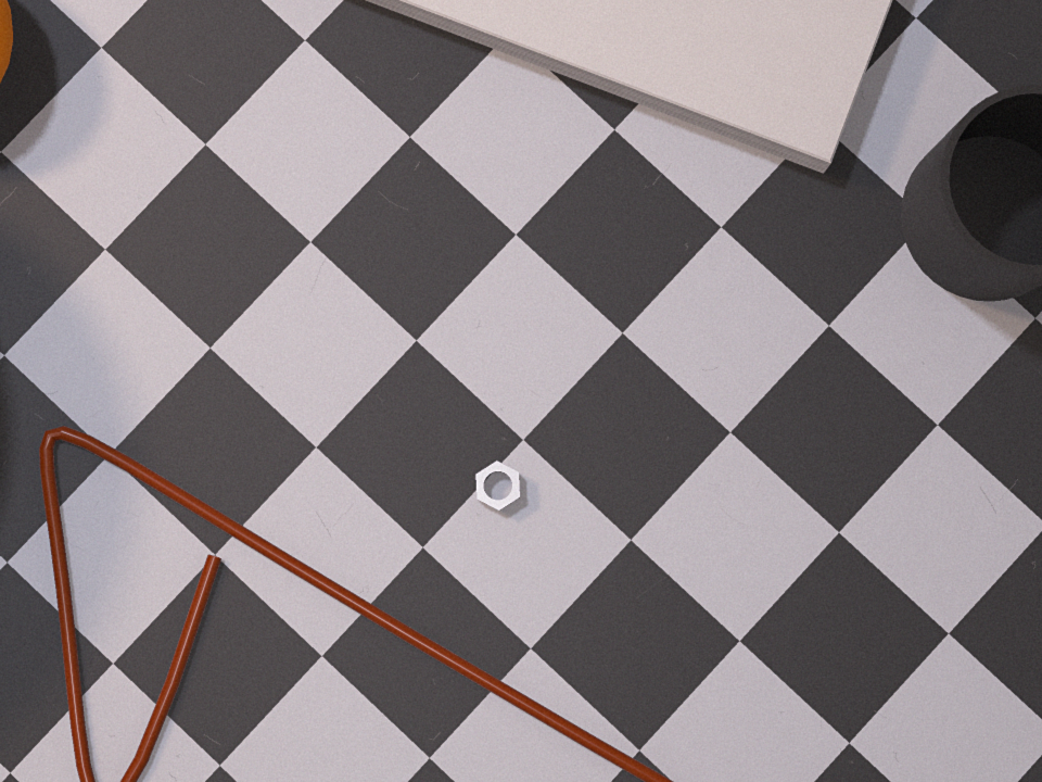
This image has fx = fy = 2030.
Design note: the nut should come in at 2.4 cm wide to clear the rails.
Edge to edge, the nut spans 1.6 cm.
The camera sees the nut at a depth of 75.8 cm.
